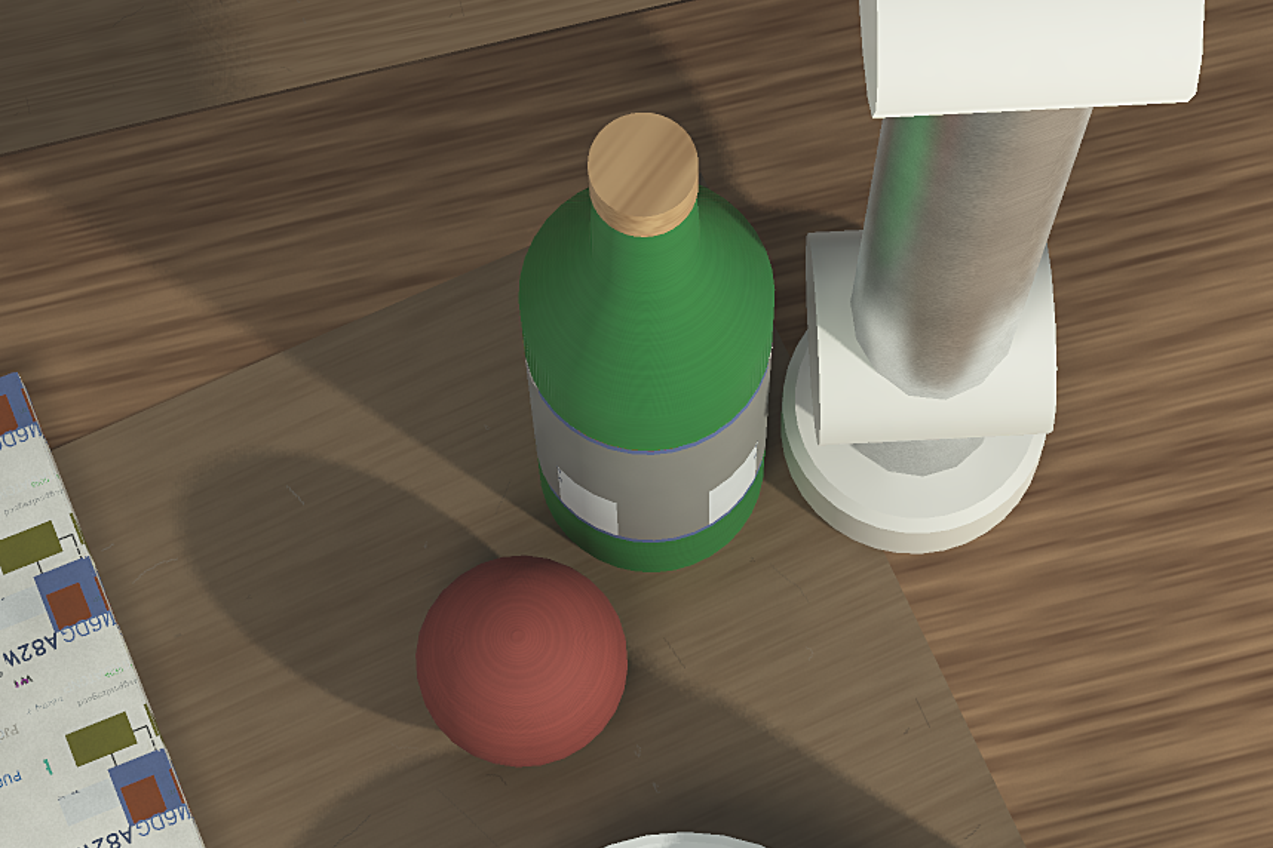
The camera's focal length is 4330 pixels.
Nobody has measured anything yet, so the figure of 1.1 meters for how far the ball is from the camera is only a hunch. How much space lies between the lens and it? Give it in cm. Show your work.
Physical size ~ 6.8 cm
Opposite edges: (416, 661), (626, 661)
Size in the image = 626 - 416 = 210 px
Distance from the camera = focal length * physical size / size in the image = 4330 * 6.8 / 210 = 140.2 cm
